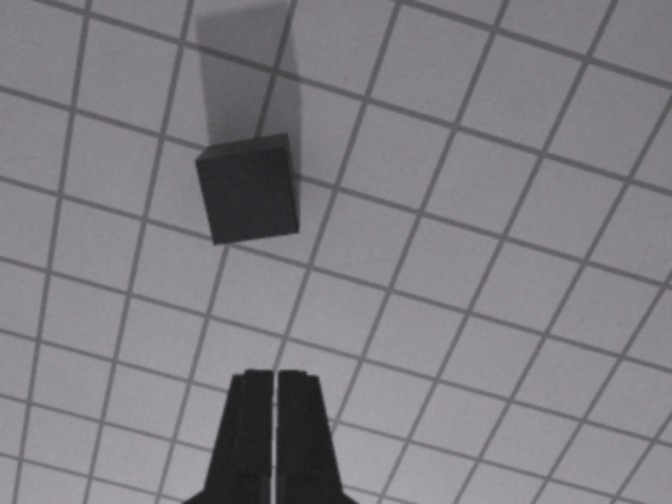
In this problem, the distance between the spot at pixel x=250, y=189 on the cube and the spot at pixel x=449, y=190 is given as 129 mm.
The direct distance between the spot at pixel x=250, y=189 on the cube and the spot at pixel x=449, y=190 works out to 129 mm.
